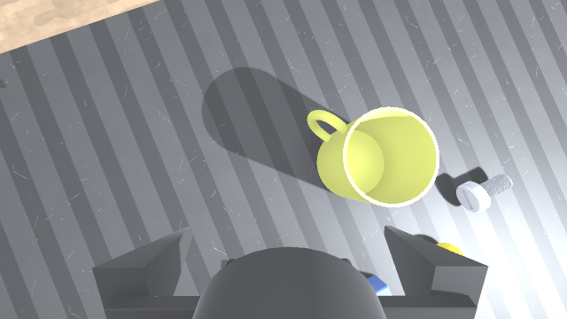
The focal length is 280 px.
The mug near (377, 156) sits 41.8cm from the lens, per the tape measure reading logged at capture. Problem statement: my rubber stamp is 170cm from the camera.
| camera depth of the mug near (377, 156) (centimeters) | 41.8 |
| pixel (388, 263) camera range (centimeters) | 41.4 |
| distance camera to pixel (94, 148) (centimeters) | 38.7 |
